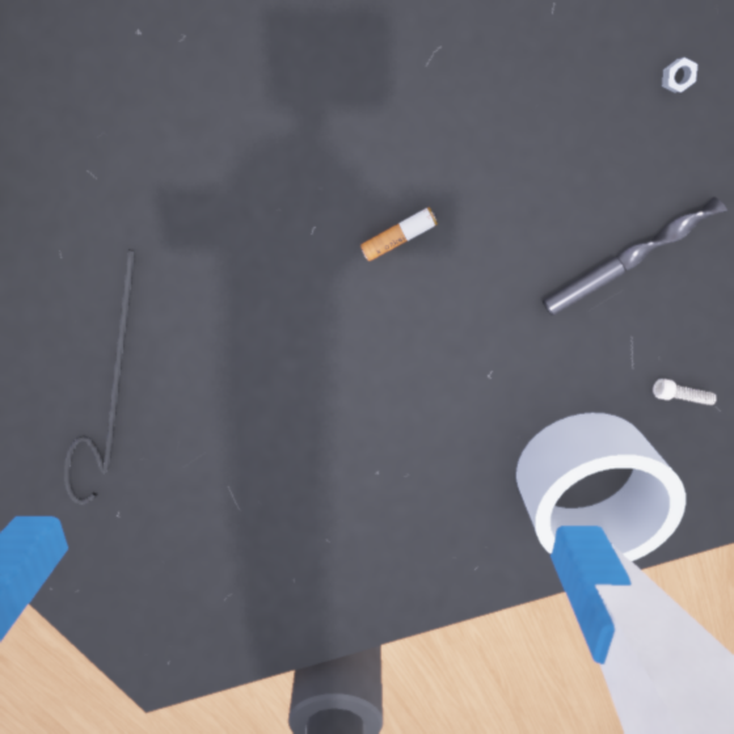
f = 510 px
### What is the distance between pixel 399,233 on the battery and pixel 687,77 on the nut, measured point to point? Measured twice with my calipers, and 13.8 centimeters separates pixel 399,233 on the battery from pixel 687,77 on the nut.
From pixel 399,233 on the battery to pixel 687,77 on the nut it is 13.8 centimeters.

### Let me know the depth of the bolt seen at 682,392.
In camera coordinates, the bolt seen at 682,392 has a depth of 28.3 centimeters.

